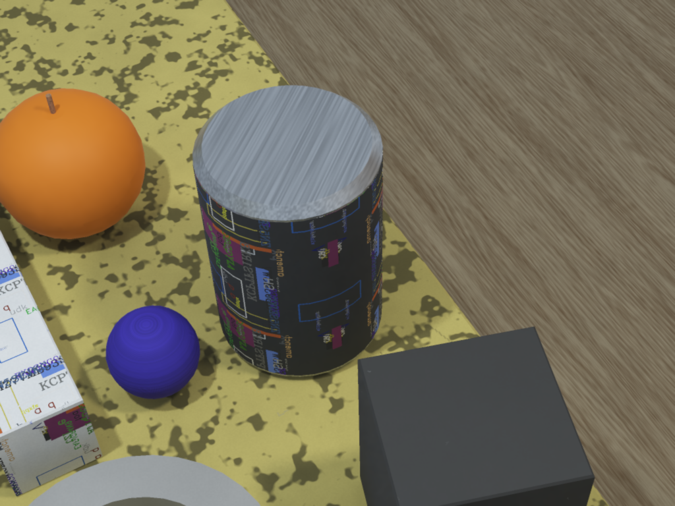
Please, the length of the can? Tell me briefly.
12.6 centimetres end to end.
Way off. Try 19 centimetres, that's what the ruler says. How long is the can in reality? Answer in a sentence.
It's 19 centimetres, as stated.
